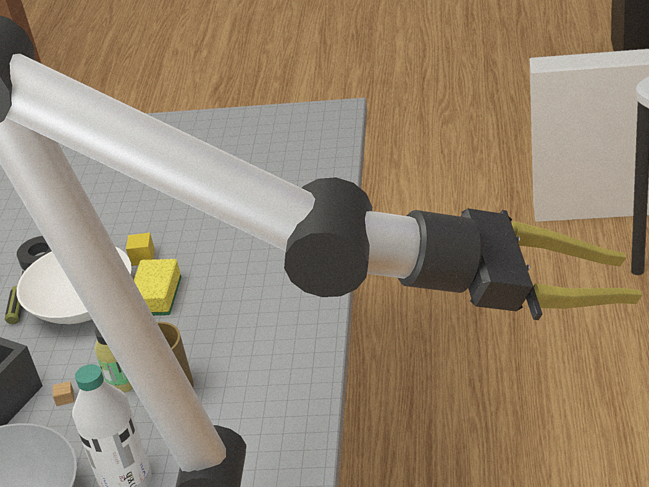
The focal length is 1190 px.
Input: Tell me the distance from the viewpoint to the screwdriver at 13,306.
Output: I'd estimate 1.72 metres.
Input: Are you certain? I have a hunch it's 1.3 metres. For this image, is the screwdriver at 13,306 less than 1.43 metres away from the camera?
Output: Nope.
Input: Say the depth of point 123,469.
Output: The camera is 1.41 metres from point 123,469.
